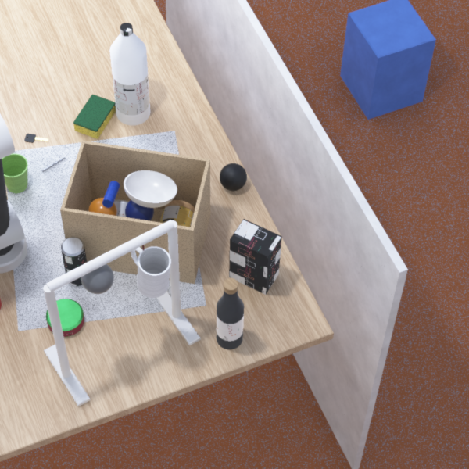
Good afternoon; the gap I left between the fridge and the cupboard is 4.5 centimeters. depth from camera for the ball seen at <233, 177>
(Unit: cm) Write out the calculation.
Real size ~ 6.4 cm
Edge pixels: (220, 177), (246, 177)
Apparent size = 246 - 220 = 26 px
Focal length ~ 1220 px
Depth = focal length * real size / apparent size = 1220 * 6.4 / 26 = 300.3 cm
